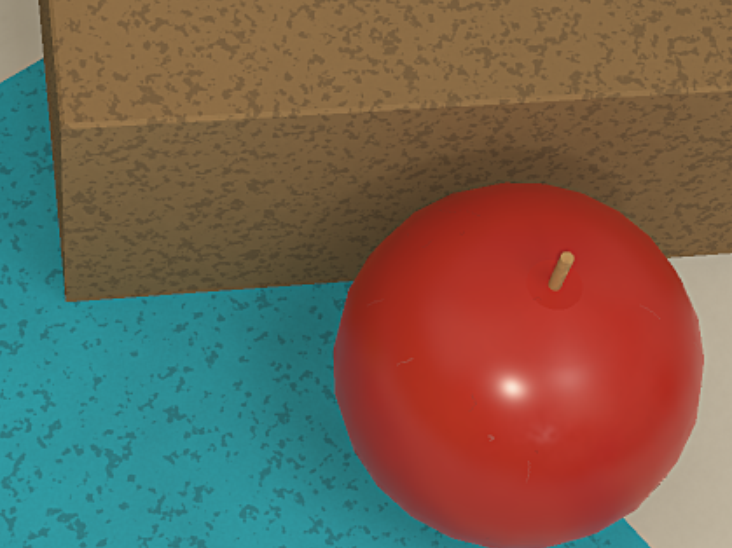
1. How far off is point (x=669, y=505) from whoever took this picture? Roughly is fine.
In camera coordinates, point (x=669, y=505) has a depth of 15 in.
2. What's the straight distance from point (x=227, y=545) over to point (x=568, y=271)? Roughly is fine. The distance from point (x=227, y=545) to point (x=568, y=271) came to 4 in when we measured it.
The segment joining point (x=227, y=545) and point (x=568, y=271) has a length of 4 in.
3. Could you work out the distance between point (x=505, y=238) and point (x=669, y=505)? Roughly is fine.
As the crow flies, point (x=505, y=238) to point (x=669, y=505) is 4 in.
